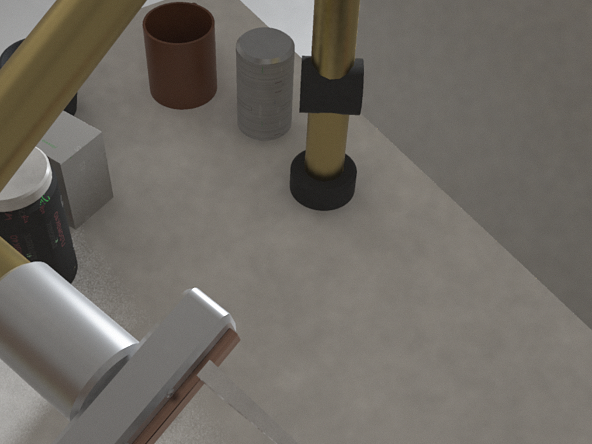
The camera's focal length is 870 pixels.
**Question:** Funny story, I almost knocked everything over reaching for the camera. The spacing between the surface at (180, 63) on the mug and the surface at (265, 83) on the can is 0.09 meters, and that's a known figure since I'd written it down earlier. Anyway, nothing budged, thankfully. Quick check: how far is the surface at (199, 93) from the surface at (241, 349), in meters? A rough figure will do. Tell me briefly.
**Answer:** Straight line: 0.28 meters.

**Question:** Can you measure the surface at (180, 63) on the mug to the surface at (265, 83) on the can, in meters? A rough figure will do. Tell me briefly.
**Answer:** Based on your figure, 0.09 meters.

